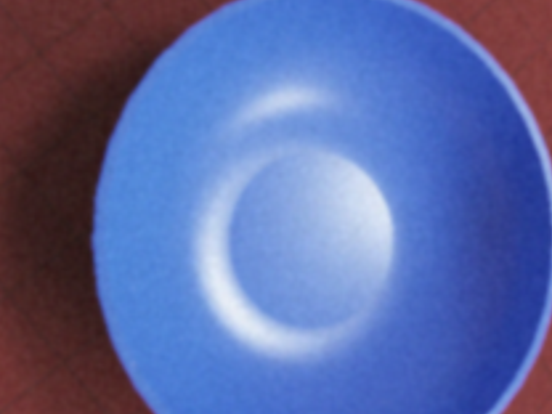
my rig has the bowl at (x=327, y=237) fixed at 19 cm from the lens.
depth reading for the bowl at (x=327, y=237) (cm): 19
